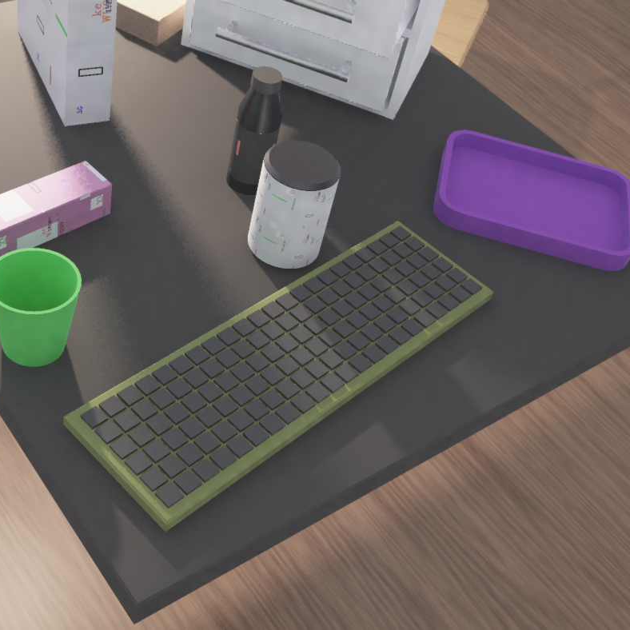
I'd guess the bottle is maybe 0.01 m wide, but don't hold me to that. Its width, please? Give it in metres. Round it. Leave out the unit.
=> 0.04
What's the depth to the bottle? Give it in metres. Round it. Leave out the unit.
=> 1.01
